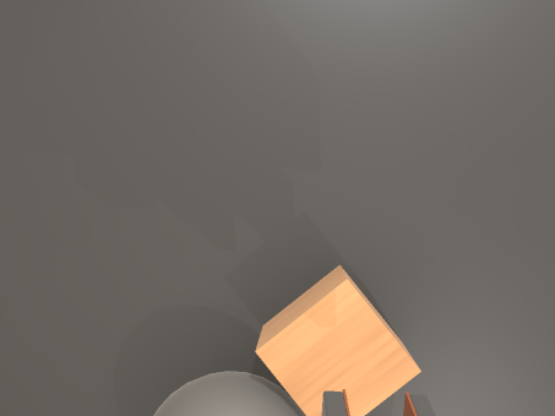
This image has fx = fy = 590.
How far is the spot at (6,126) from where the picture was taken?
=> 25.2cm
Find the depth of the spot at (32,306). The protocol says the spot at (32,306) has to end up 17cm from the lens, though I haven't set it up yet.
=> 25.4cm
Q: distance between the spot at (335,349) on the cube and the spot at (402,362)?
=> 2.4cm
